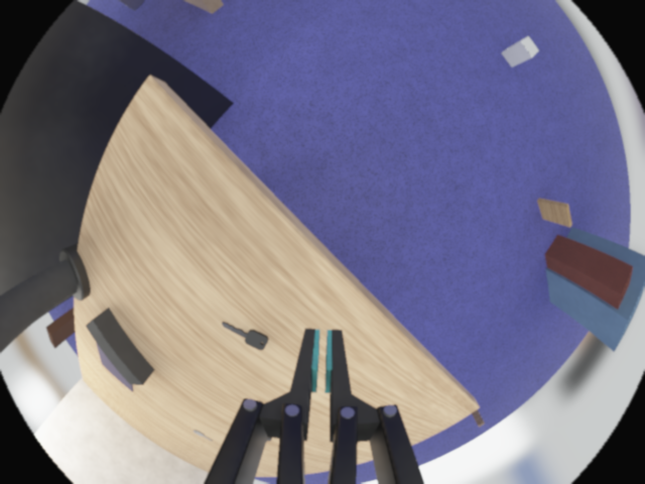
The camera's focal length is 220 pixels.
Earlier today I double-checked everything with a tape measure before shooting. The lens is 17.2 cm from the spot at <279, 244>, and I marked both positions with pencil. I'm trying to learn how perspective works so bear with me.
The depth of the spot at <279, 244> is 17.2 cm.
